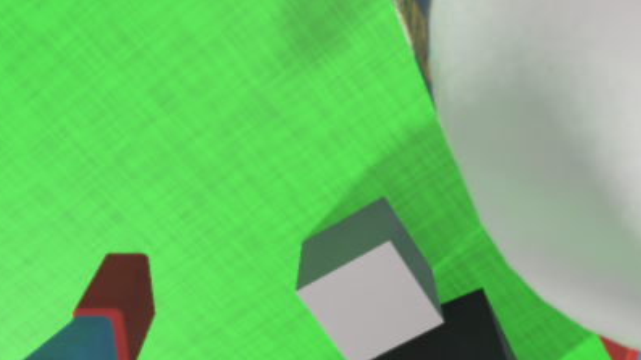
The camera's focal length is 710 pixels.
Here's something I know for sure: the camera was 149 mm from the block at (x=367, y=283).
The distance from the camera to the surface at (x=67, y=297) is 180 mm.
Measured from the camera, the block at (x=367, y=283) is 149 mm away.
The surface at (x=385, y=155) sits 163 mm from the camera.
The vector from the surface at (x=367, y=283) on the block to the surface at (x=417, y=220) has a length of 27 mm.
